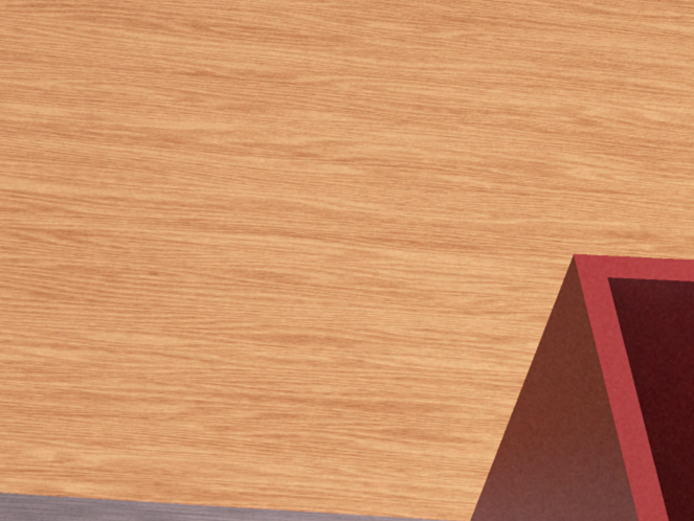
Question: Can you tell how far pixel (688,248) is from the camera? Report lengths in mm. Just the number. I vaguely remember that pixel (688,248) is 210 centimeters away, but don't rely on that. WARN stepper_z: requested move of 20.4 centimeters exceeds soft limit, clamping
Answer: 2340

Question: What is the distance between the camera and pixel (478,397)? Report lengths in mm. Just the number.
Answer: 2199

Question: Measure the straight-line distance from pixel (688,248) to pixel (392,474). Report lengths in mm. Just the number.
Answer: 329

